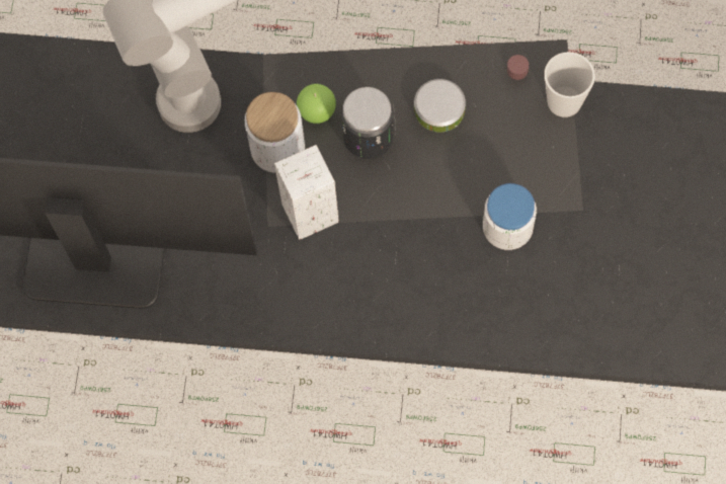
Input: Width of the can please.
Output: around 0.08 m
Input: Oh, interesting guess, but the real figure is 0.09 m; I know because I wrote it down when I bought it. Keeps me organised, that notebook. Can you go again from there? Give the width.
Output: 0.09 m
